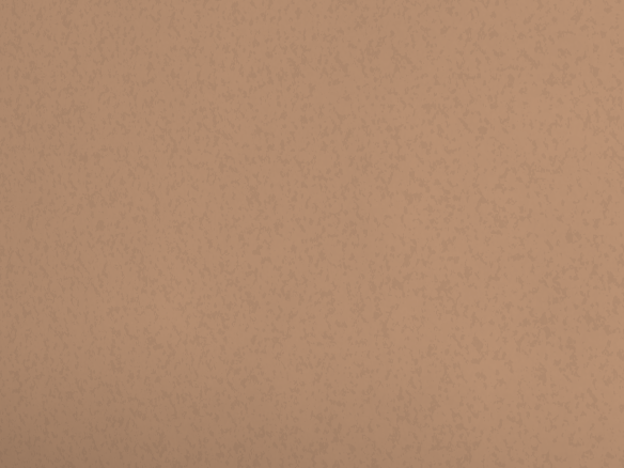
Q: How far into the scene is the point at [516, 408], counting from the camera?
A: Around 388 mm.
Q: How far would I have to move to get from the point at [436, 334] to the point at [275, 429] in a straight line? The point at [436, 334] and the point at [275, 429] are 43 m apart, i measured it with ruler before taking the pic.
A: It looks closer to 43 mm, so I'd double-check that 43 m.
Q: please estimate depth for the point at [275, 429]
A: Around 428 mm.
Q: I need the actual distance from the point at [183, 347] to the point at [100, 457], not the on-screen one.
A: Around 33 mm.
